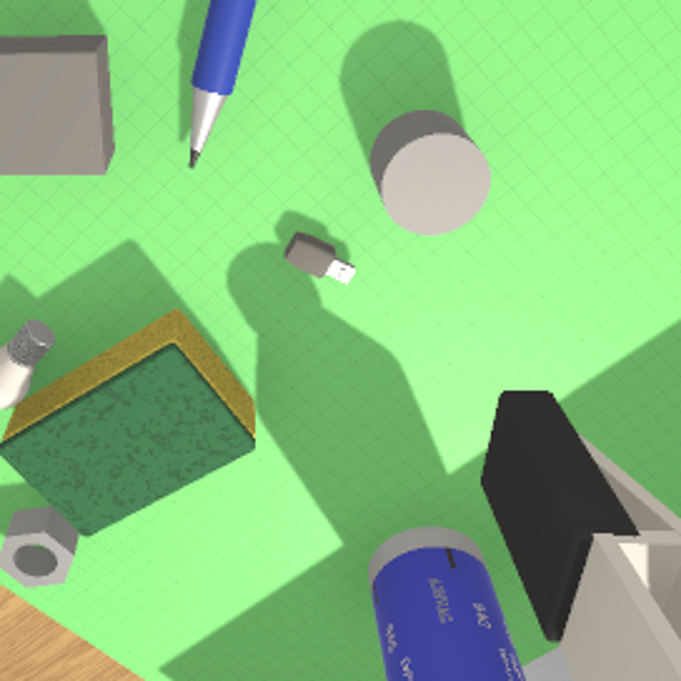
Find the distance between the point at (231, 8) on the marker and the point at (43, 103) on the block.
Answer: About 81 millimeters.
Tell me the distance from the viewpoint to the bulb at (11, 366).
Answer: Depth: 371 millimeters.
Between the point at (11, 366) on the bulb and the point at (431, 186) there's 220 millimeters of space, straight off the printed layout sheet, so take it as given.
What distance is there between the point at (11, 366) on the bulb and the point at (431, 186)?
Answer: 220 millimeters
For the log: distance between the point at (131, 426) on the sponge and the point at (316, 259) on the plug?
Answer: I get 124 millimeters.
